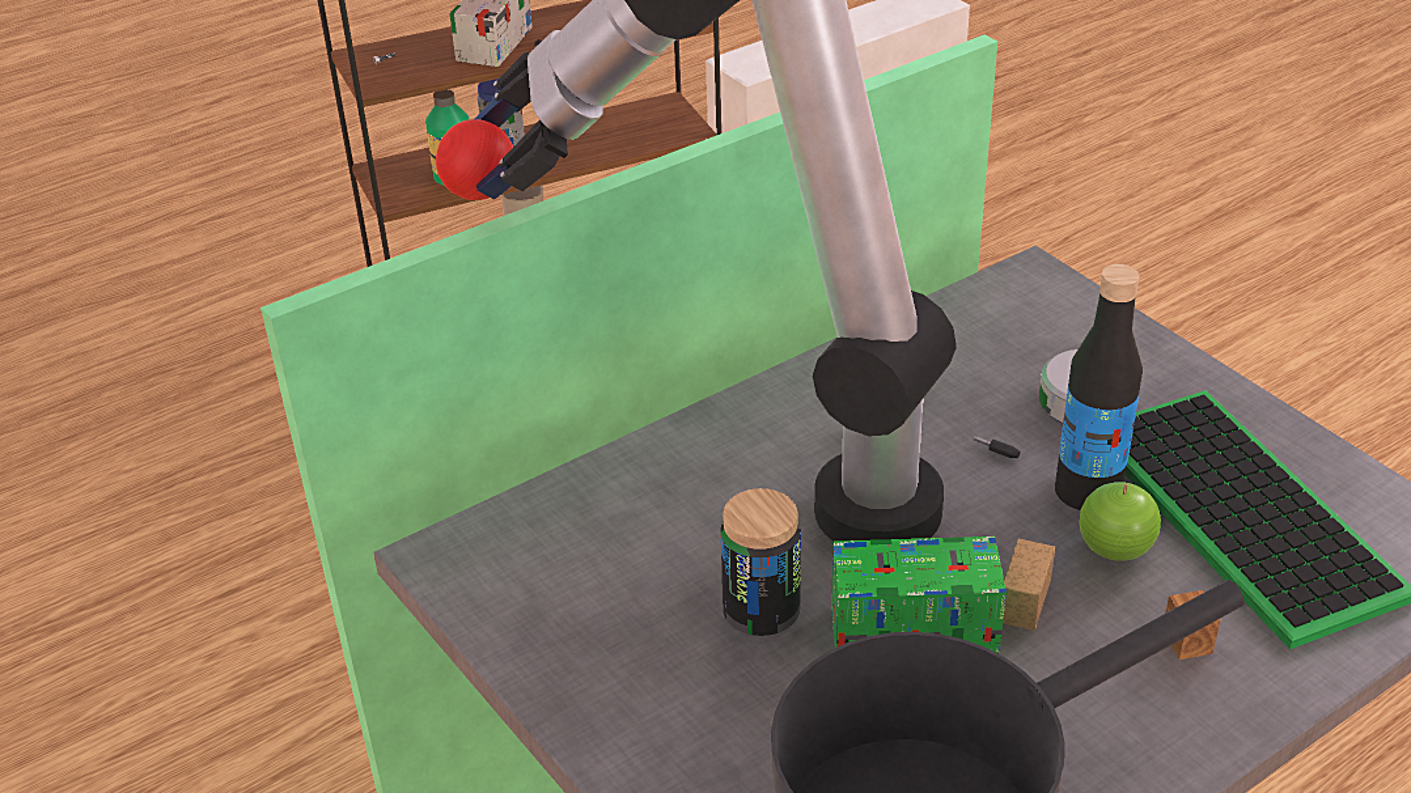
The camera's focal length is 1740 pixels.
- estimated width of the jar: 0.06 m.
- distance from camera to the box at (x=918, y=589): 1.35 m.
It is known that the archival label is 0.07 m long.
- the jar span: 0.12 m.
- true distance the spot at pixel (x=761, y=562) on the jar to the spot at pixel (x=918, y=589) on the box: 0.12 m.
